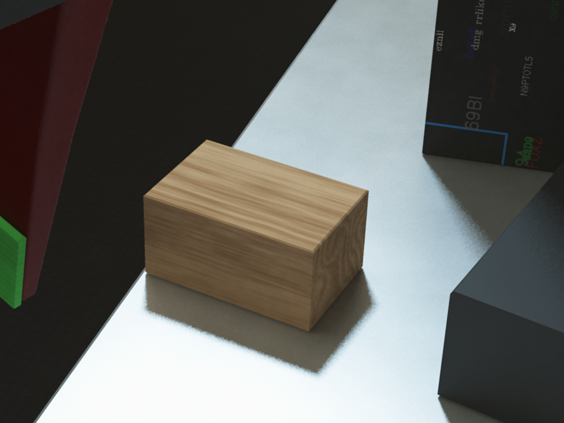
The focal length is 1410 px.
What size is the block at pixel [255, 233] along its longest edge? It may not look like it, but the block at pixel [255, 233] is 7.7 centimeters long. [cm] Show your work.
Physical size = 7.7 cm, as given
No estimate is needed, so the answer is 7.7 cm.
